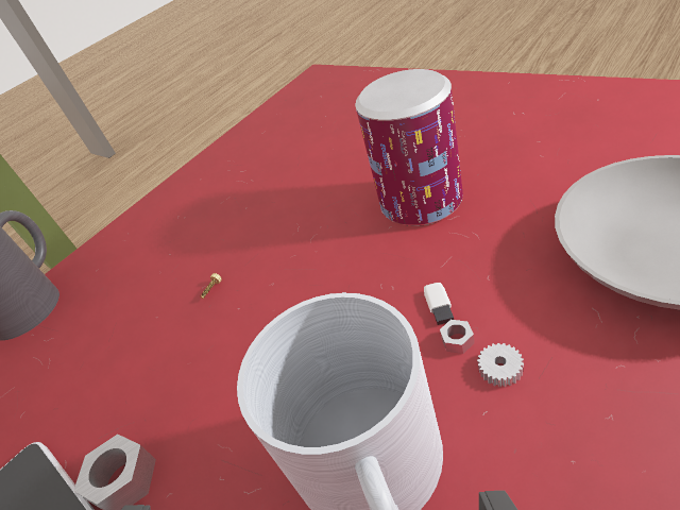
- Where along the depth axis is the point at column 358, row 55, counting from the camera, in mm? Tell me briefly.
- The depth is 2689 mm.
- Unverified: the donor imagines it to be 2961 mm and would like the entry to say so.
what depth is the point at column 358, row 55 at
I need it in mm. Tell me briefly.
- The depth is 2689 mm.
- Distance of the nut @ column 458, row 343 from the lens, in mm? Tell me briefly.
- Approximately 326 mm.
